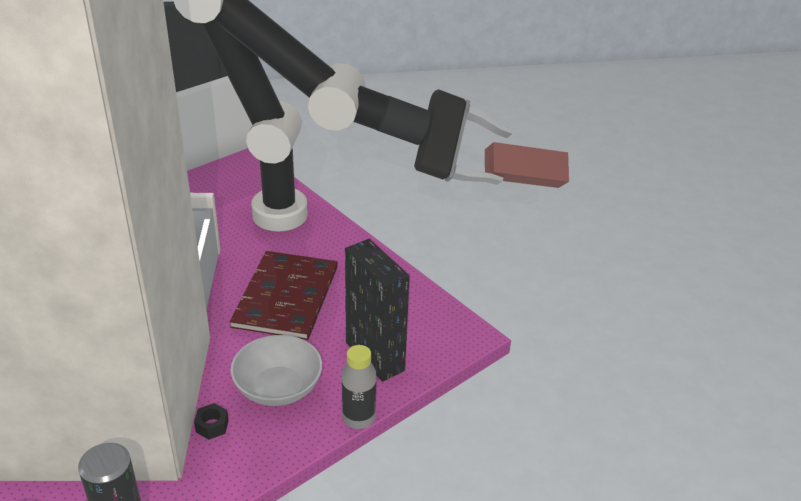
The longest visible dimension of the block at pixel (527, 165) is 13.7 cm.
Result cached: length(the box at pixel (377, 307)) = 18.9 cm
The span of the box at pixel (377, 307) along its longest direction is 18.9 cm.
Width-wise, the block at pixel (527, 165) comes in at 5.7 cm.
